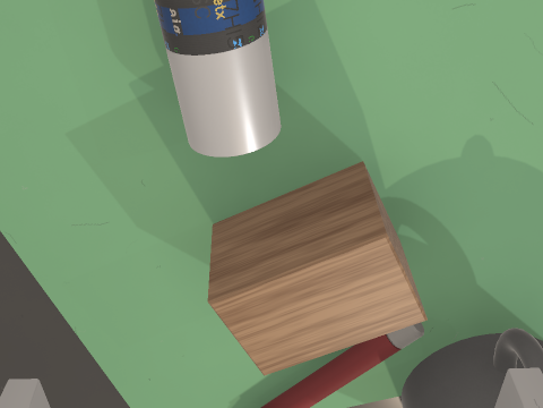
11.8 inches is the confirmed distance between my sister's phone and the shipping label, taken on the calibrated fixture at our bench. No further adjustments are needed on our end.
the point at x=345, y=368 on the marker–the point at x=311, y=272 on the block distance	4.1 inches
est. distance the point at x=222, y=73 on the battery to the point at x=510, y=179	5.3 inches
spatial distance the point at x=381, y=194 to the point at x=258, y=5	4 inches
